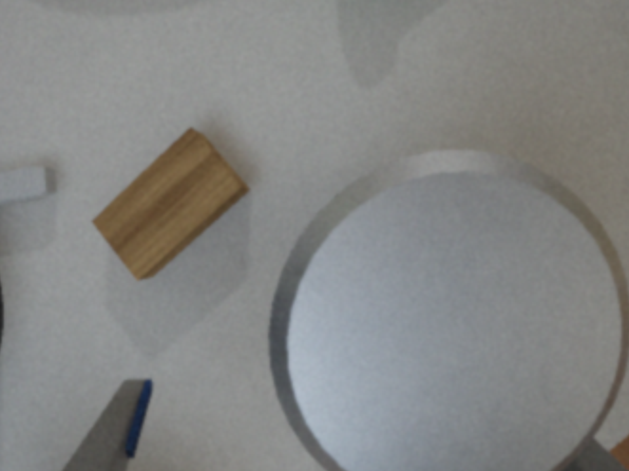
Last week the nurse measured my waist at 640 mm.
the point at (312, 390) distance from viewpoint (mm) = 96
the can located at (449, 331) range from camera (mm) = 94
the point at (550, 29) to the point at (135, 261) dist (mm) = 183
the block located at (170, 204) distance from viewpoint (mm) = 206
